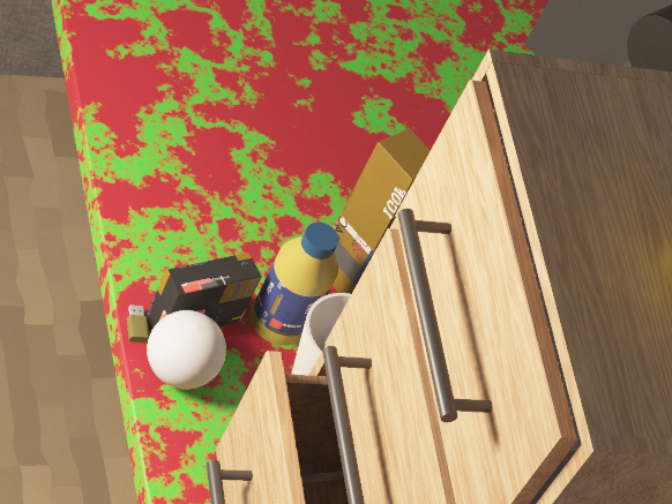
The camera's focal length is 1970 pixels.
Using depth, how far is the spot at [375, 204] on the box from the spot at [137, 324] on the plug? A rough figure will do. 0.2 meters
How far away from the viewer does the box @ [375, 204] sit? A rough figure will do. 1.7 meters
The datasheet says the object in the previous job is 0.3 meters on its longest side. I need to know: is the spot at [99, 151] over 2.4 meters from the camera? no
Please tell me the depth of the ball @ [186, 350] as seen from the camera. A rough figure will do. 1.6 meters
